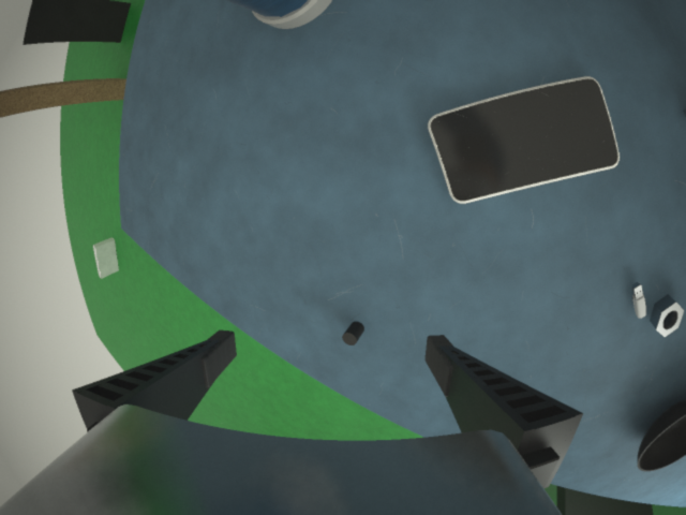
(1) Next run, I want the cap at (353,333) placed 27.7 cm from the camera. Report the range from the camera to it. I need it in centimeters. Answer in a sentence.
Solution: The cap at (353,333) sits 27.6 cm from the camera.
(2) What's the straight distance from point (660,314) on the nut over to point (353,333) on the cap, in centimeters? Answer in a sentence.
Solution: From point (660,314) on the nut to point (353,333) on the cap it is 30.6 cm.
